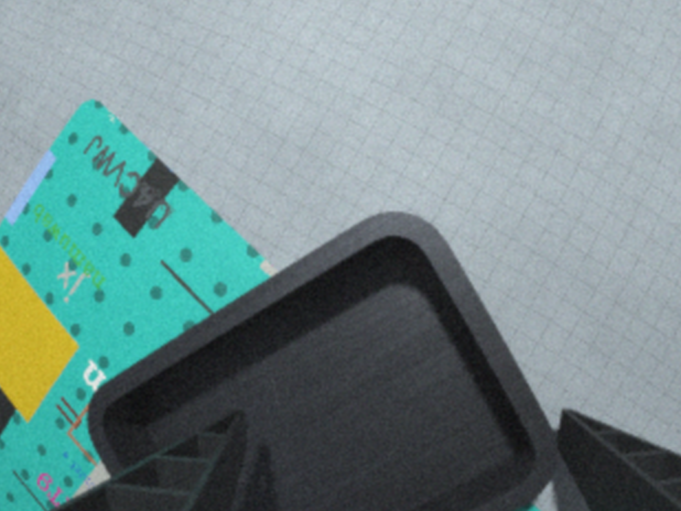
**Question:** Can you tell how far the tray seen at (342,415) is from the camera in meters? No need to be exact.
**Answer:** 0.18 m.

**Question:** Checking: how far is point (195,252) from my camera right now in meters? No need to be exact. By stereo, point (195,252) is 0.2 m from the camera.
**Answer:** 0.2 m.

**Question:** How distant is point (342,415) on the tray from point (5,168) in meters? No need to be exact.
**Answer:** 0.19 m.

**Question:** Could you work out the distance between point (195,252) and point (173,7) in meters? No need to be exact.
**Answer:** 0.11 m.

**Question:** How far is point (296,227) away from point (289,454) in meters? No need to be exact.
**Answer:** 0.08 m.

